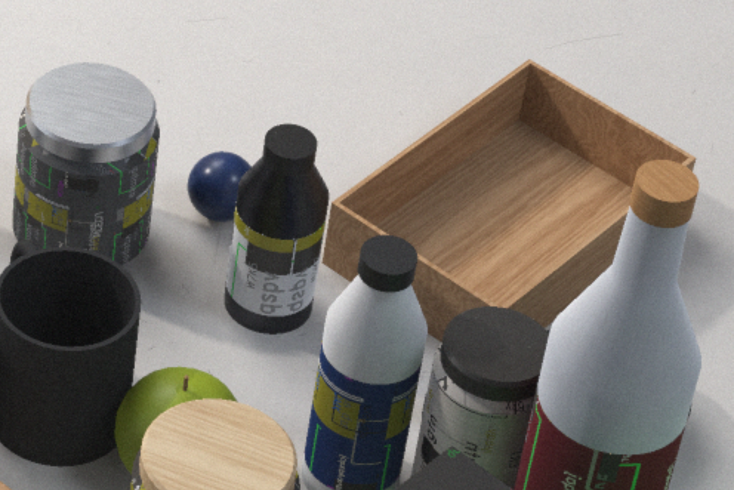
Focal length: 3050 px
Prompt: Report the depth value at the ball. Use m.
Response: 1.84 meters

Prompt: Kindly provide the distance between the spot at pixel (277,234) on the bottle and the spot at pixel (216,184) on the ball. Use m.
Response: 0.1 meters

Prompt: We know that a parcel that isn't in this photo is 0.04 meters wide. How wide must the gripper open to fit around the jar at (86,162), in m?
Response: 0.08 meters

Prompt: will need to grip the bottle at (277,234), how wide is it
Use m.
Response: 0.05 meters

